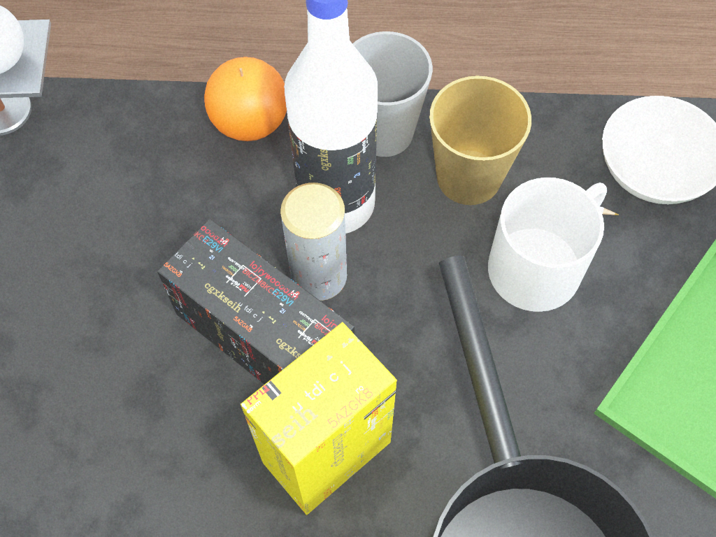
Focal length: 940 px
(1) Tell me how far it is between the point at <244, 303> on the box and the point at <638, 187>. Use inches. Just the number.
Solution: 16.4
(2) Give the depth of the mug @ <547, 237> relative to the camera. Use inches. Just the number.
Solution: 35.9
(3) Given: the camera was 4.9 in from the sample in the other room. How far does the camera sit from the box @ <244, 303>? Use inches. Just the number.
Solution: 30.8
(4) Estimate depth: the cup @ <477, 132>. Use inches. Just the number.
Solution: 36.7
